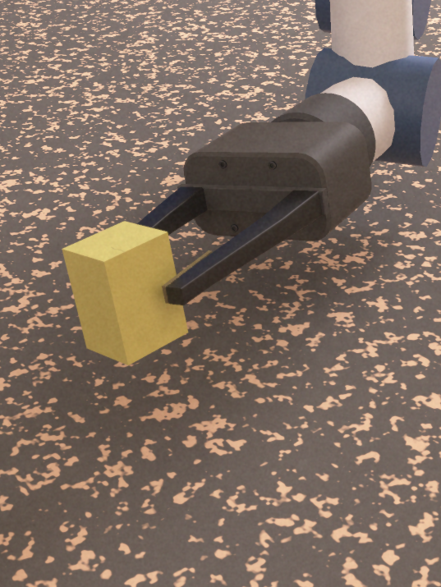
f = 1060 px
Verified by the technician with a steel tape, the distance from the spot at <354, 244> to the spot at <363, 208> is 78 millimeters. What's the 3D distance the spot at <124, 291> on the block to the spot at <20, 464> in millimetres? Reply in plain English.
Straight line: 146 millimeters.

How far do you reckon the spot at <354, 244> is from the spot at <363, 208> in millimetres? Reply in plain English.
I get 78 millimeters.

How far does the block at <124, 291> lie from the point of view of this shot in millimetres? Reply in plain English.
657 millimeters.

